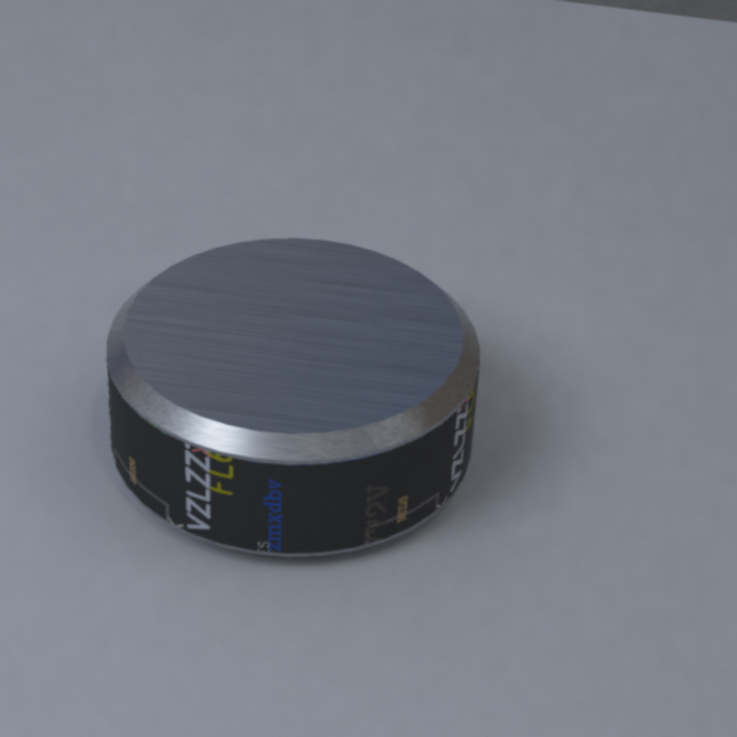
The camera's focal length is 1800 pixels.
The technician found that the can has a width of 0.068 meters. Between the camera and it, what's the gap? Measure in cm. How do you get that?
Real size ≈ 6.8 cm (your figure)
Edge pixels: (108, 398), (476, 398)
Apparent size = 476 - 108 = 368 px
Distance = focal length · real size / apparent size = 1800 · 6.8 / 368 = 33.3 cm
